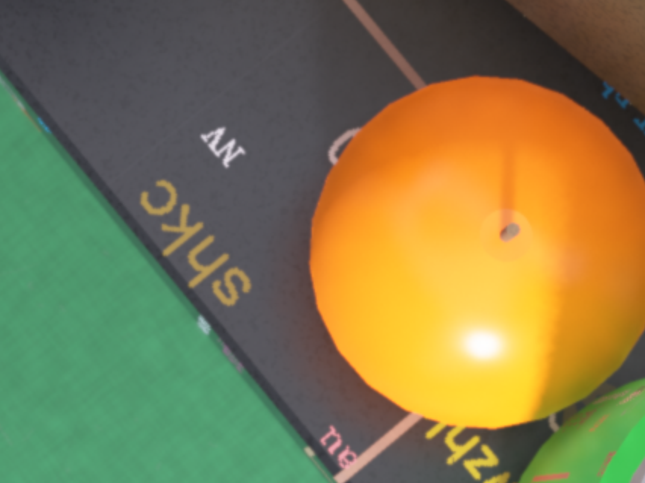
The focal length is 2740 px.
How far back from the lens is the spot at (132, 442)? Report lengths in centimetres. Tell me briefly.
Somewhere near 134.3 centimetres.
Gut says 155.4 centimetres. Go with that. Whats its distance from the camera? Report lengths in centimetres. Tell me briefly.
Depth: 134.3 centimetres.
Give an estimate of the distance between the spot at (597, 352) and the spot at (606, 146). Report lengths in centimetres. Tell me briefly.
Close to 3.9 centimetres.
